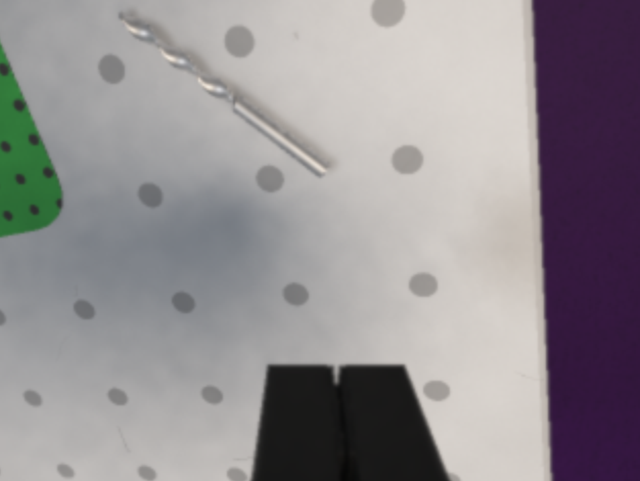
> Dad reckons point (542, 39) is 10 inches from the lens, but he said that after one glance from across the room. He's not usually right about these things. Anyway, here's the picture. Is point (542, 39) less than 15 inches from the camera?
no
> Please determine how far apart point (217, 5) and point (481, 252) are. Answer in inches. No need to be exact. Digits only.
3
